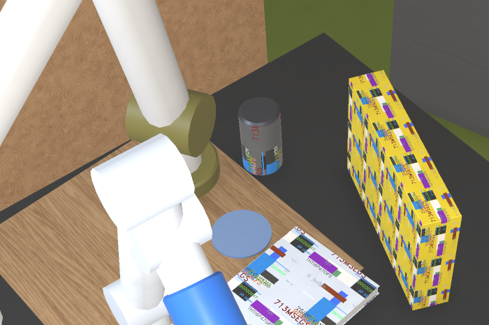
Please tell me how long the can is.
about 0.13 m

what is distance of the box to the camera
about 1.36 m

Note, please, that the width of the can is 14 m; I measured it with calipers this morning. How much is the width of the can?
14 m can't be right. It looks like about 0.07 m.

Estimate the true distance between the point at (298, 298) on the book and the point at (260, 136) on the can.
about 0.28 m

